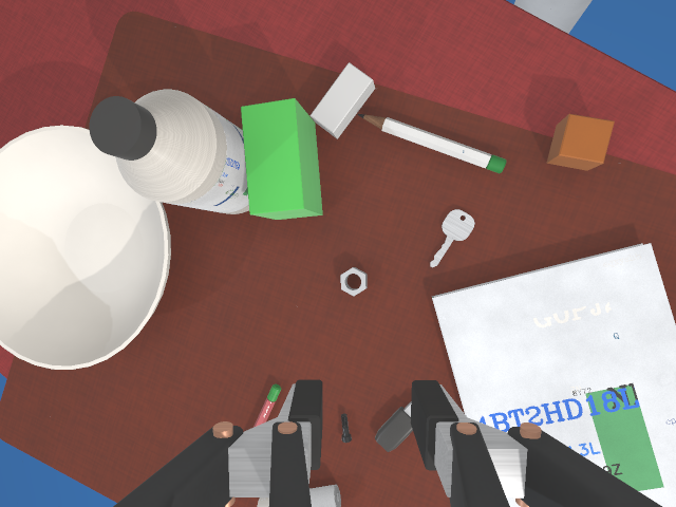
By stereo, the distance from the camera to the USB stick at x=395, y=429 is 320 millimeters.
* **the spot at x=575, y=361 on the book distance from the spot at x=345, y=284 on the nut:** 171 millimeters
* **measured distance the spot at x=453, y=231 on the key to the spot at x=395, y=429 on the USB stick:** 156 millimeters
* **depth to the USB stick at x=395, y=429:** 320 millimeters
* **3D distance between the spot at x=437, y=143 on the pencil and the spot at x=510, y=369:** 172 millimeters
